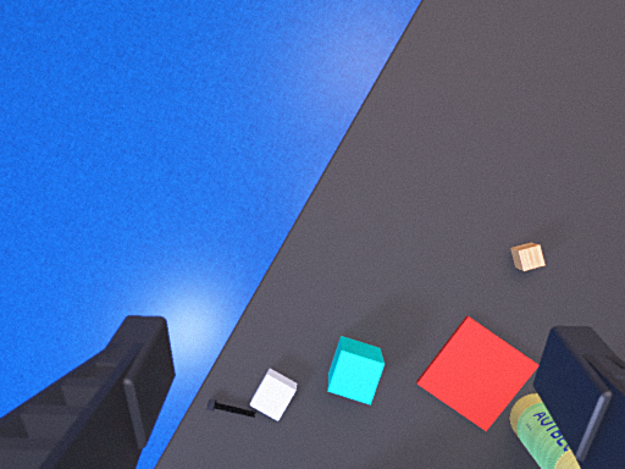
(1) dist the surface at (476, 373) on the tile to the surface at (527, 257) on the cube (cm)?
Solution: 10.7 cm
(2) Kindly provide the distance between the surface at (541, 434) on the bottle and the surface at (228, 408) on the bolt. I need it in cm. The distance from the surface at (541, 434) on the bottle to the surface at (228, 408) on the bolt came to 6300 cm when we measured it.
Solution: 6300 cm can't be right. It looks like about 25.1 cm.
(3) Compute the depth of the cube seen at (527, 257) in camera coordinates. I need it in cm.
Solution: 33.9 cm
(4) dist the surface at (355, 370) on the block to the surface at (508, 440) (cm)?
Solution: 15.8 cm
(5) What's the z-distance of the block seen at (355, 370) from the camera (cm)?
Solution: 33.7 cm
